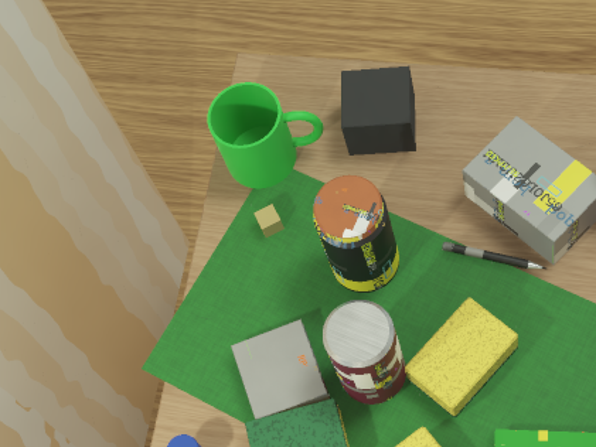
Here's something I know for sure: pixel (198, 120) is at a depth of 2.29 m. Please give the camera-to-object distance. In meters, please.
2.29
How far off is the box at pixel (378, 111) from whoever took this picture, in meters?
1.43
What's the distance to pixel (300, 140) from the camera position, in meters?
1.47
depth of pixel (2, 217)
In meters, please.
1.51
